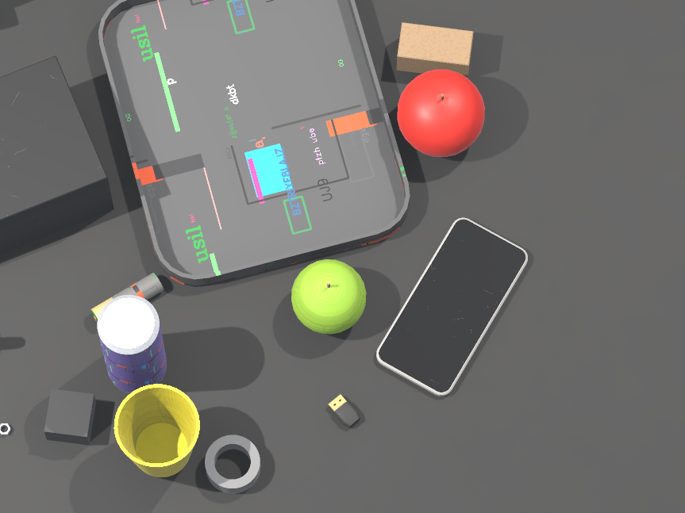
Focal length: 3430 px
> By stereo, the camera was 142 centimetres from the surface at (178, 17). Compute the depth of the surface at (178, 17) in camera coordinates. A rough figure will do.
142 centimetres
